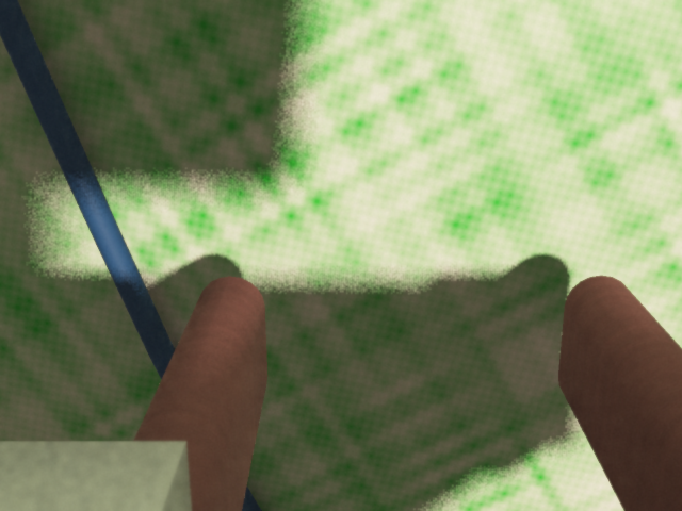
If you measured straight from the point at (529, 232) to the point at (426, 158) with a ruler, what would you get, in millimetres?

22 millimetres

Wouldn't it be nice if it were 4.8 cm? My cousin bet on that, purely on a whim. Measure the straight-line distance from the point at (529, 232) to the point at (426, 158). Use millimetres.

22 millimetres

